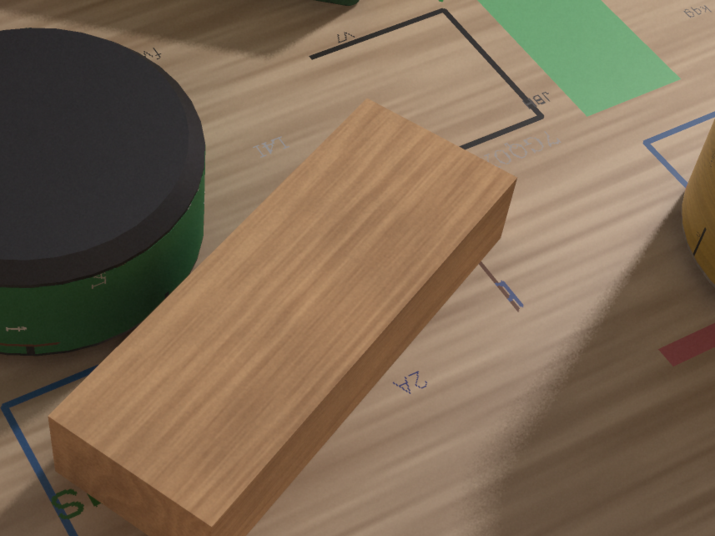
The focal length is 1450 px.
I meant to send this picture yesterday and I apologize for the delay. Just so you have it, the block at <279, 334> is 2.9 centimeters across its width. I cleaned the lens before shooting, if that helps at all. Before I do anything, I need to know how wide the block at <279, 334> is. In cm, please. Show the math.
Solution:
True size = 2.9 cm, as given
Answer: 2.9 cm
